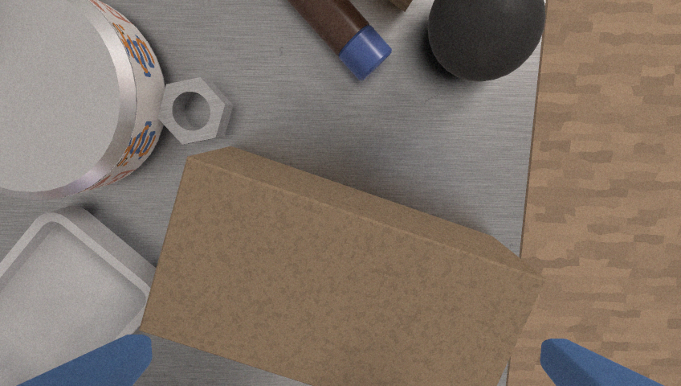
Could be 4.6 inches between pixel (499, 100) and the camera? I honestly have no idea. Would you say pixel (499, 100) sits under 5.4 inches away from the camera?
No.
